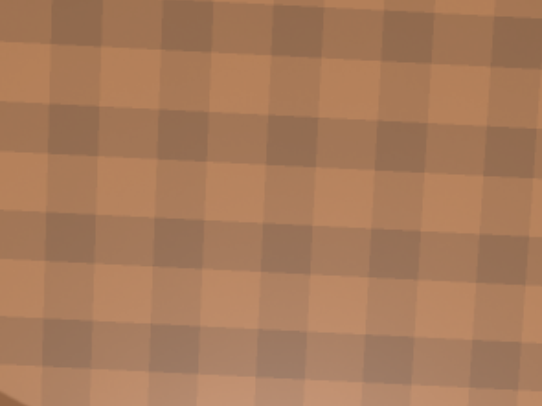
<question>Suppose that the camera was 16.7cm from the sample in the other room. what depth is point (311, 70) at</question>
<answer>About 18.7cm</answer>
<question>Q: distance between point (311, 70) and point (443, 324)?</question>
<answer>About 5.8cm</answer>
